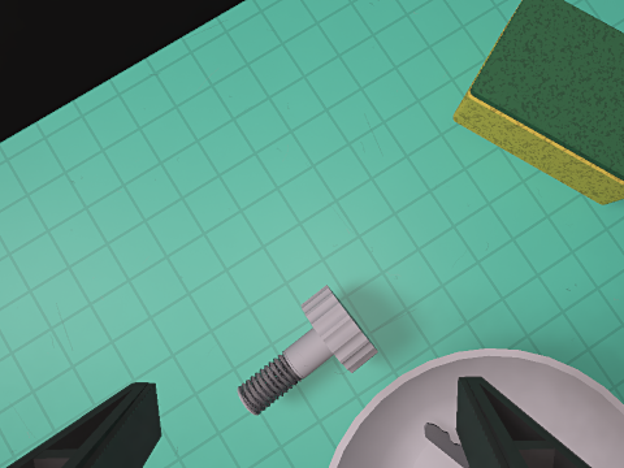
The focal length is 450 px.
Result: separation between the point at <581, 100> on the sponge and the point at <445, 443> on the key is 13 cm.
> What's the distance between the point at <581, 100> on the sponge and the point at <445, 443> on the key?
13 cm.
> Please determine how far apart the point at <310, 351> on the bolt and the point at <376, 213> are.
6 cm.
